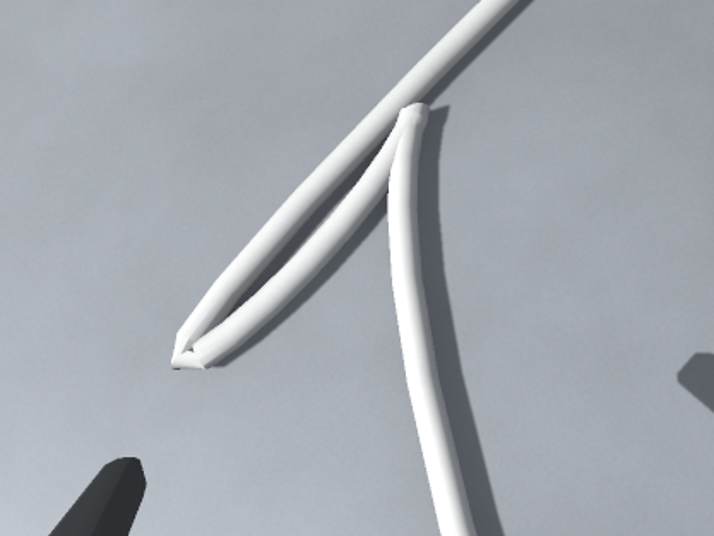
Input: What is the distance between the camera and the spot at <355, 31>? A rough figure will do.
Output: Approx. 21 cm
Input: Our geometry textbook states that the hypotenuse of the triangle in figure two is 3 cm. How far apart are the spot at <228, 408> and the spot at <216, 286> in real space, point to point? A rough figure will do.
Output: Approx. 3 cm
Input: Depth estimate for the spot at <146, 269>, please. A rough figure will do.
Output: Approx. 20 cm
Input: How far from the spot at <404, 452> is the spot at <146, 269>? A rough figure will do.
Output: Approx. 8 cm
